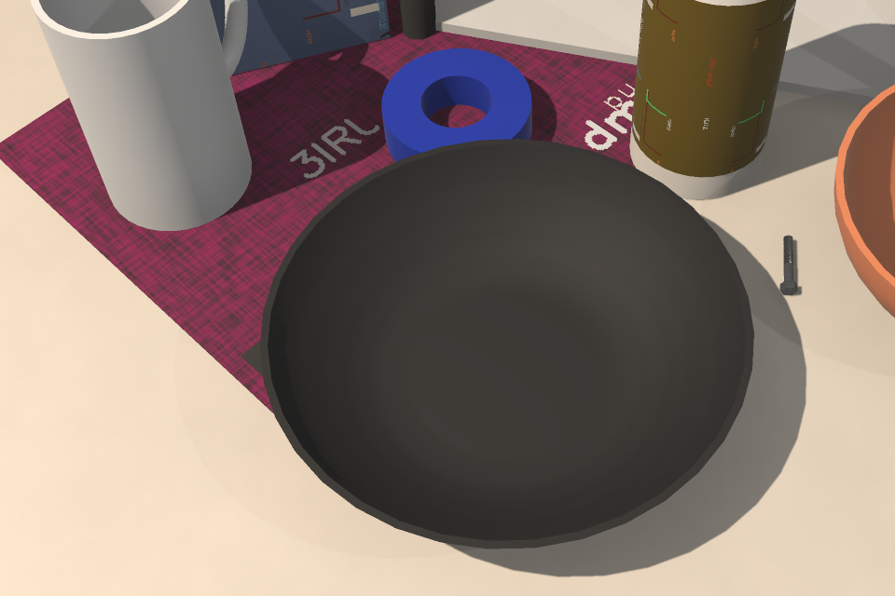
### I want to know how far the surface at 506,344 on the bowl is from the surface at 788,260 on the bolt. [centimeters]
It's about 12.4 cm.

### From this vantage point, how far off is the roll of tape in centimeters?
Depth: 60.6 cm.

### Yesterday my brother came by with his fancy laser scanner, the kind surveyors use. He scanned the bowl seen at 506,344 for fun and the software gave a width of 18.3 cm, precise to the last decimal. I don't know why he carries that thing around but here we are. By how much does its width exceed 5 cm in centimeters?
Going by the figure you gave, it's 13.3 cm.

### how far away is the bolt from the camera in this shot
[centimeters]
54.9 cm.

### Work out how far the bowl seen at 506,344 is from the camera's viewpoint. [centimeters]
The camera is 53.3 cm from the bowl seen at 506,344.

